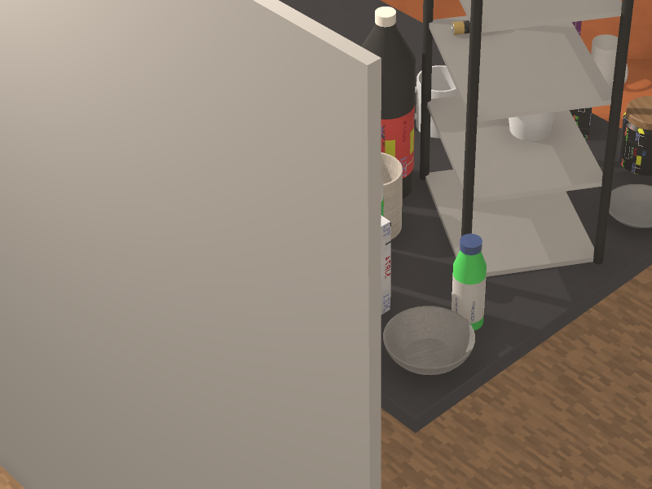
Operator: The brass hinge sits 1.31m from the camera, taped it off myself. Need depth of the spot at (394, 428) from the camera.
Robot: That's 3.25m.
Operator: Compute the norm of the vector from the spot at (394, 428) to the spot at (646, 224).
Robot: 1.03m
